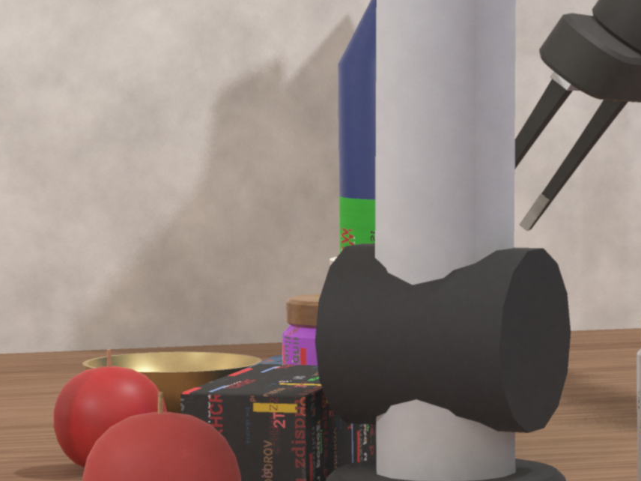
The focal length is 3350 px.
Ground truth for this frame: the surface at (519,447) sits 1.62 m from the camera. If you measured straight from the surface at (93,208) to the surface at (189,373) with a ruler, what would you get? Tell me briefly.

The Euclidean distance from the surface at (93,208) to the surface at (189,373) measures 0.37 m.

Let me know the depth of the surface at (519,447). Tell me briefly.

The distance from the camera to the surface at (519,447) is 1.62 m.

